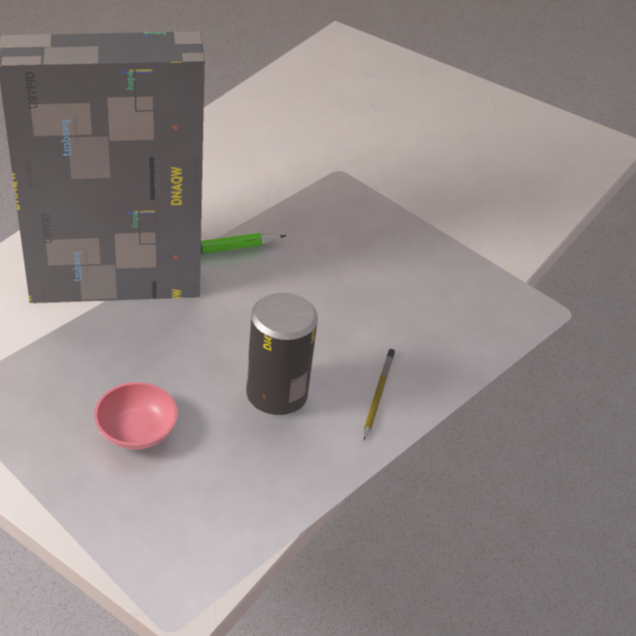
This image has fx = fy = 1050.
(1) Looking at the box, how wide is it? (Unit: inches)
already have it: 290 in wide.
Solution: It looks closer to 7.8 in, so I'd double-check that 290 in.
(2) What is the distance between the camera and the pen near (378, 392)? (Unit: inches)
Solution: The depth is 44.1 in.
